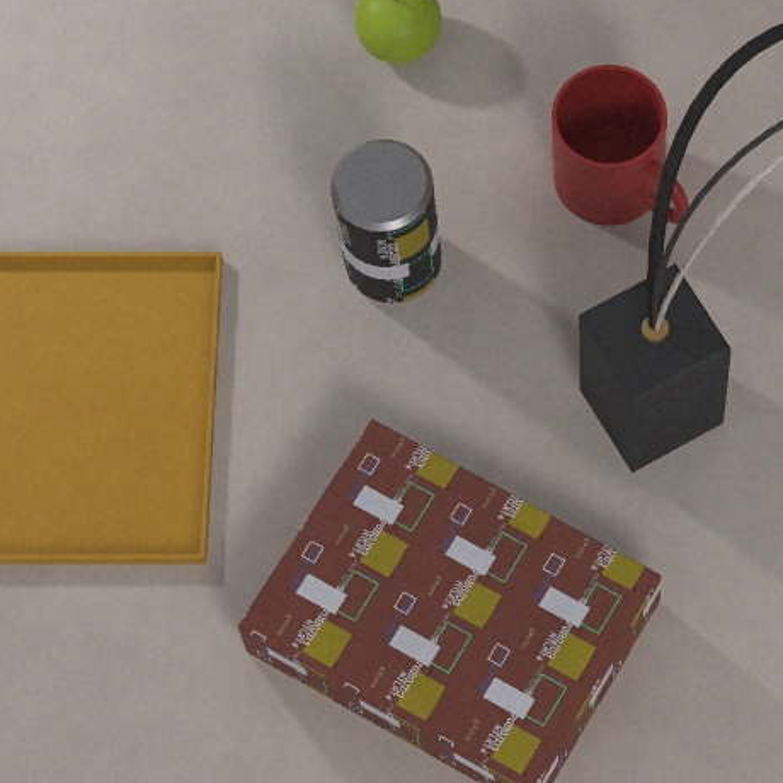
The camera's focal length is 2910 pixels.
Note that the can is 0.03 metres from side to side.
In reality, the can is 0.03 metres wide.
